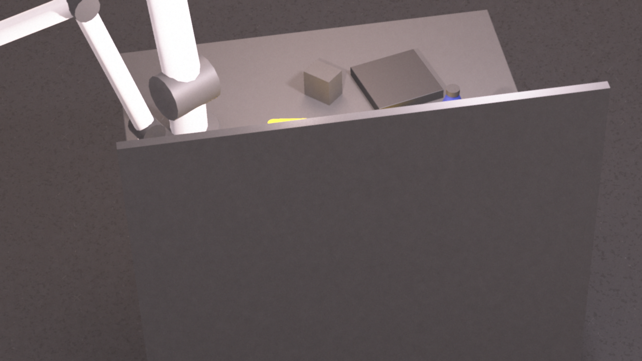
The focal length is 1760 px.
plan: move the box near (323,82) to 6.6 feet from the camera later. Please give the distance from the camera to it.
12.9 feet
